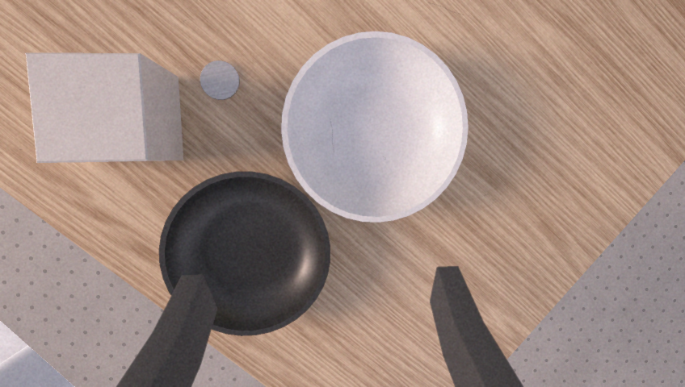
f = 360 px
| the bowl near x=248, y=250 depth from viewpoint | 21.1 cm |
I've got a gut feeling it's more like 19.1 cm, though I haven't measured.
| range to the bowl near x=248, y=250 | 21.1 cm |
